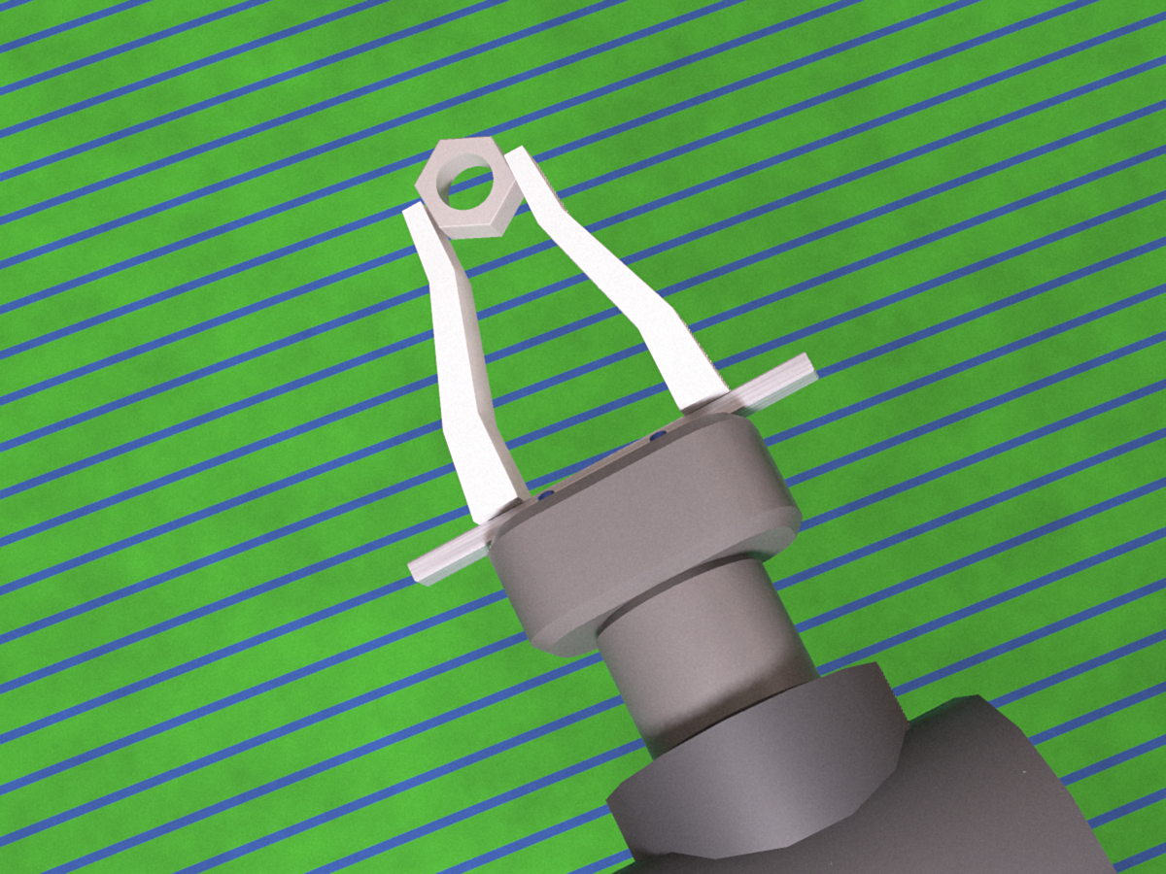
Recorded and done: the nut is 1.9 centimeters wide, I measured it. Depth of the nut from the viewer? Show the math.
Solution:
Real size ≈ 1.9 cm (your figure)
Endpoints: (430, 211), (508, 165)
Size in pixels = √((508 − 430)² + (211 − 165)²) = 91 px
Focal length ≈ 2630 px
Distance from the camera = focal length × real size / size in pixels = 2630 × 1.9 / 91 = 54.9 cm
